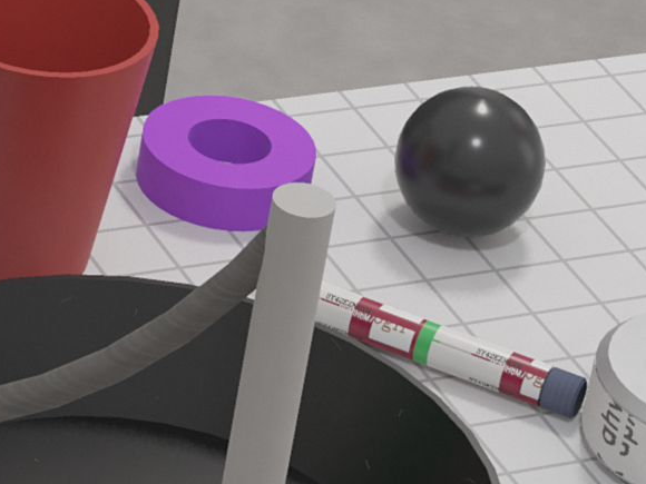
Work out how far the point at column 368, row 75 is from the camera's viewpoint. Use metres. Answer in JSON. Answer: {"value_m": 3.49}
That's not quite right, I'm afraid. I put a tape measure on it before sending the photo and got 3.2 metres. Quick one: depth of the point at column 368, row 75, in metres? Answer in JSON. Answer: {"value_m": 3.2}
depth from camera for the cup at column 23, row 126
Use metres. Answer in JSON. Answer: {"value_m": 1.51}
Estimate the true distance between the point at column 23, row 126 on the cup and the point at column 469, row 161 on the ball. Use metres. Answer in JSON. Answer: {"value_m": 0.17}
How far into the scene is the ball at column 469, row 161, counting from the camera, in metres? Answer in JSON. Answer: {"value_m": 1.6}
